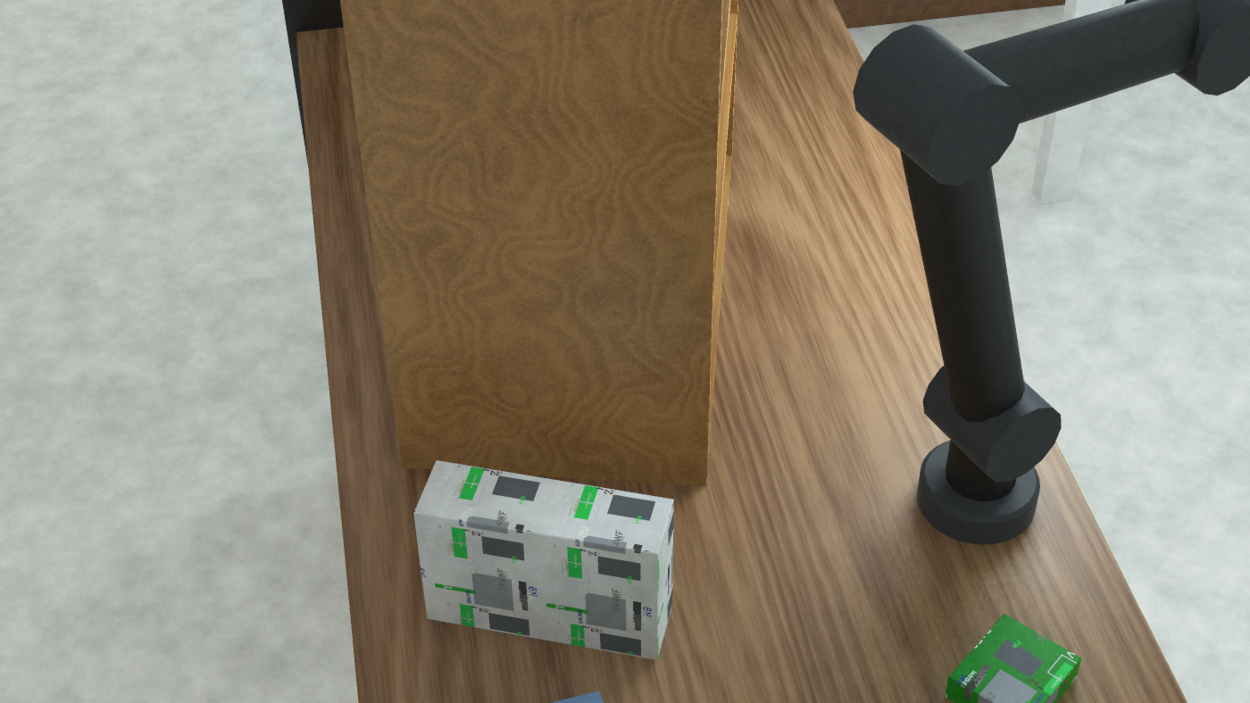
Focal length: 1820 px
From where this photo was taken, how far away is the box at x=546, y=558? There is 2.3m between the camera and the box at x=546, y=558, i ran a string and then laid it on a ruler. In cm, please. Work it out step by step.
Distance = 230.0 cm (given)
So the depth is 230.0 cm.
